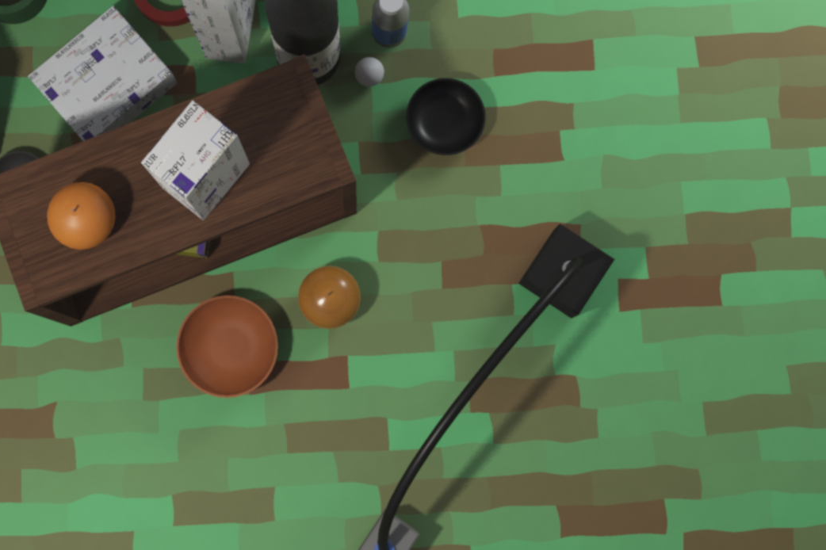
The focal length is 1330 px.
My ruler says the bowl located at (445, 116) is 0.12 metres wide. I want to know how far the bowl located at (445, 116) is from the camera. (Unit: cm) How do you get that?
True size ≈ 12.0 cm (given)
Edge pixels: (406, 116), (485, 116)
Size in the image = 485 - 406 = 79 px
Distance = focal length × true size / size in the image = 1330 × 12.0 / 79 = 202.0 cm
